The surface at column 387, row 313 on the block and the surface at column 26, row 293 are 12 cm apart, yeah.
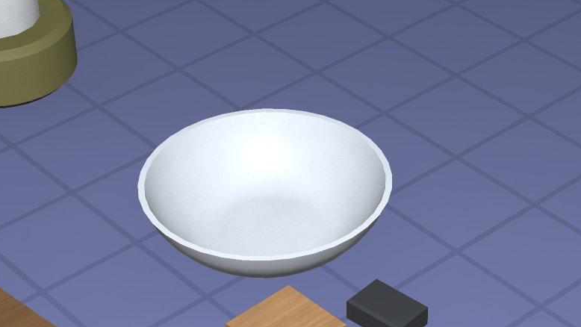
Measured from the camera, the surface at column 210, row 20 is 69 cm away.
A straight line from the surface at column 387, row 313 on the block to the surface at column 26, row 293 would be 12 cm long.
